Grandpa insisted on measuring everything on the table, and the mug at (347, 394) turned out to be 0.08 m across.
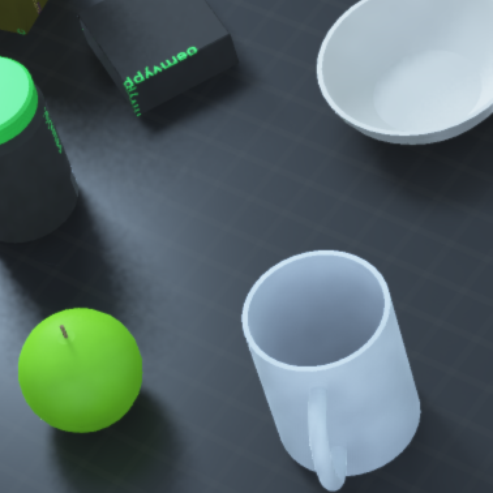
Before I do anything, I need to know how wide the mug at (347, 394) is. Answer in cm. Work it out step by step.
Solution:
Actual size = 8.0 cm (given)
No estimate is needed, so the answer is 8.0 cm.
